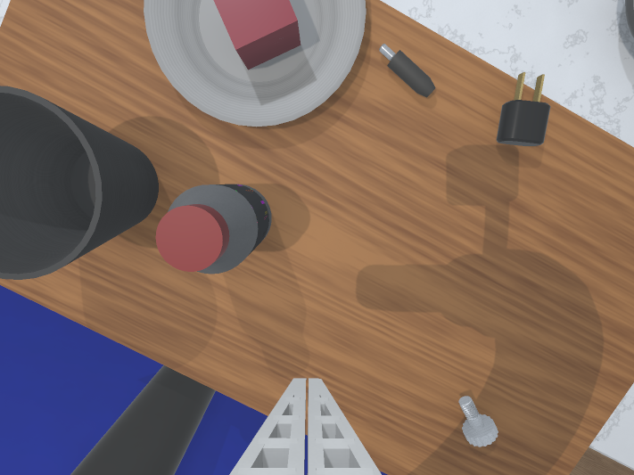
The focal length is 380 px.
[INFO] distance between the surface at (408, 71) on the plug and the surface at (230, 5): 11.6cm
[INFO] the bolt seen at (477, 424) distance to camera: 27.9cm
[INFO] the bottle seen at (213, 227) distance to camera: 16.9cm
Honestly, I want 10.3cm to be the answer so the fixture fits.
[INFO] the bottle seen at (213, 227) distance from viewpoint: 16.9cm
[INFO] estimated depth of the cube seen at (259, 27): 21.6cm
